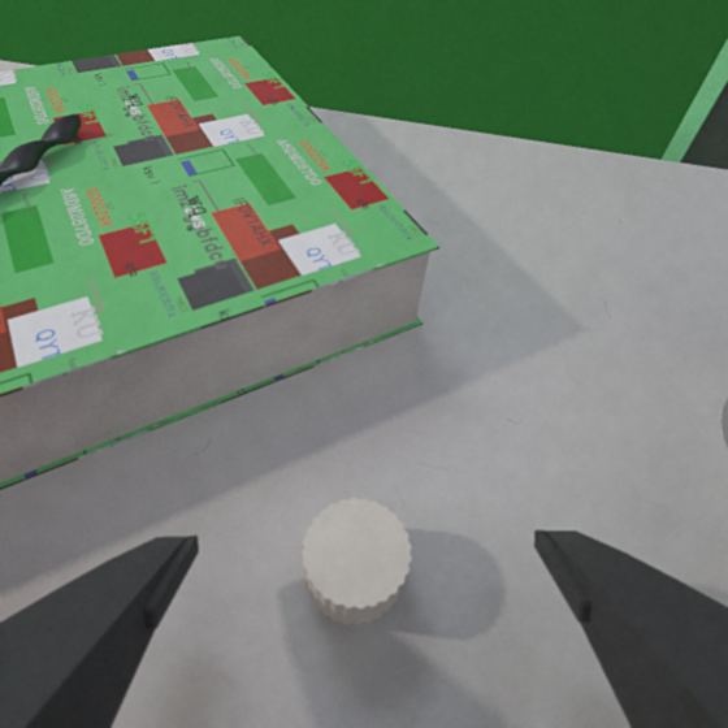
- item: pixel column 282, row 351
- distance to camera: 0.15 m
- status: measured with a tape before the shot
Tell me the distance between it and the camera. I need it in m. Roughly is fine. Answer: You said it's 0.15 m.
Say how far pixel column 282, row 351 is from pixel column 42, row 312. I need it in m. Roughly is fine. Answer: 0.06 m
